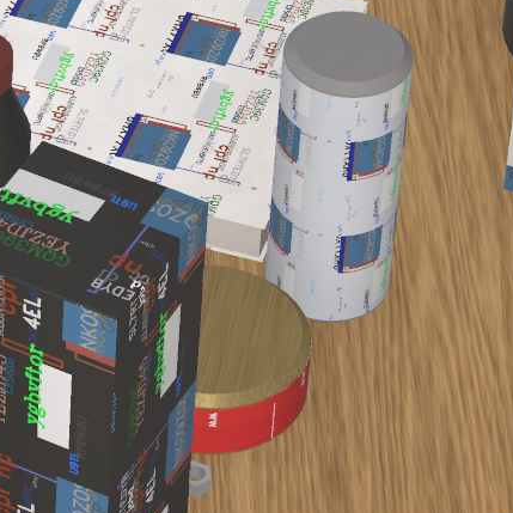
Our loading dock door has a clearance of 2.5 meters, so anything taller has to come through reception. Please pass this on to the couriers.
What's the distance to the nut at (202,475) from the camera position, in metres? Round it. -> Looks like 1.8 meters.
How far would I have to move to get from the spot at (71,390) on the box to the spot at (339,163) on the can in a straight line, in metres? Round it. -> It comes to 0.2 meters.
